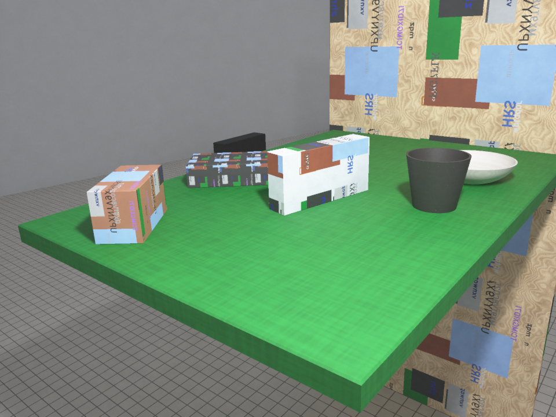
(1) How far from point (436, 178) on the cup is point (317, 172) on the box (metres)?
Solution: Roughly 0.171 m.
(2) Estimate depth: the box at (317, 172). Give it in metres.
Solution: The camera is 0.731 m from the box at (317, 172).
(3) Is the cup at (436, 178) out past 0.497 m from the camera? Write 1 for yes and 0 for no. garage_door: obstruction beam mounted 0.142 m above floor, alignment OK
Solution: 1.
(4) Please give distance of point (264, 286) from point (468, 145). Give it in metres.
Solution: I get 0.767 m.
